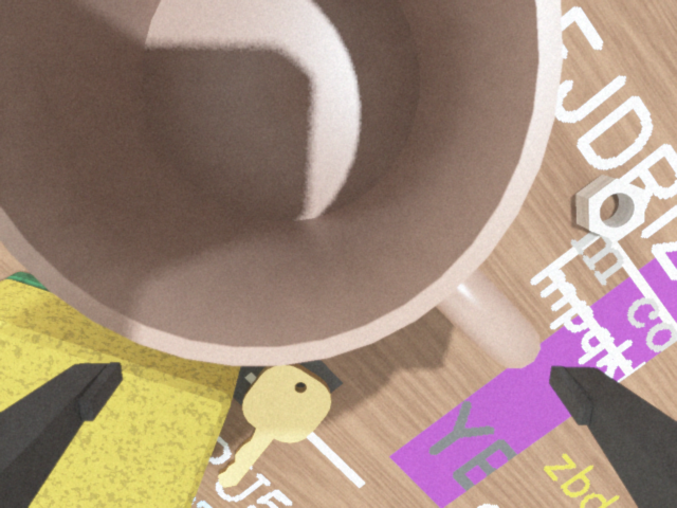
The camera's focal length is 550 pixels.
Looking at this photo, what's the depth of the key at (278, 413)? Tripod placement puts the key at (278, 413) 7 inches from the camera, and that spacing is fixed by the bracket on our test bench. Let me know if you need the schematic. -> 7 inches
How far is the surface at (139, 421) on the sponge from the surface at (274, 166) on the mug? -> 3.1 inches
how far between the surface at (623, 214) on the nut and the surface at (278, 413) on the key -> 4.8 inches
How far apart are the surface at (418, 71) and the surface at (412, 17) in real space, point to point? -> 0.6 inches
